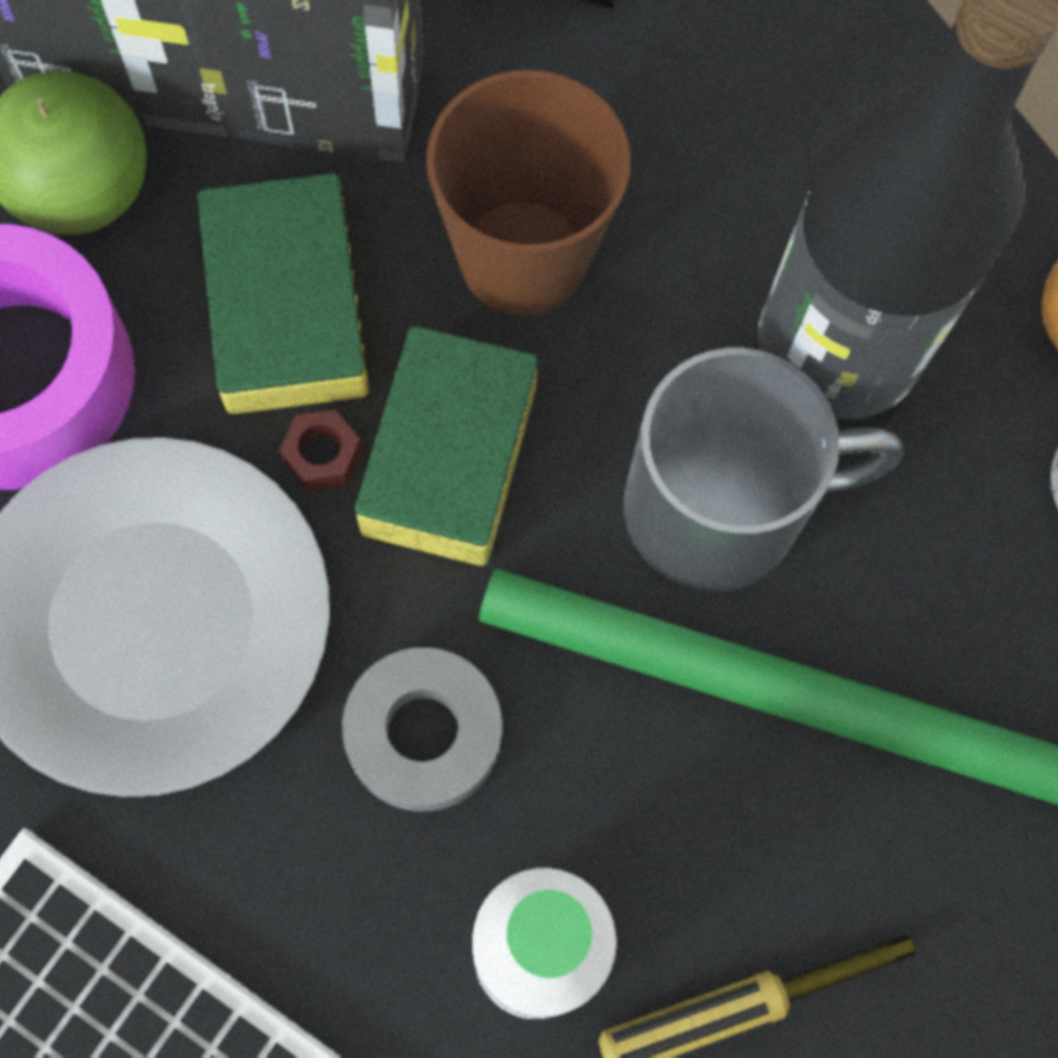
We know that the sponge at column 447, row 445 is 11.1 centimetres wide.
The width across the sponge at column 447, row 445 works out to 11.1 centimetres.
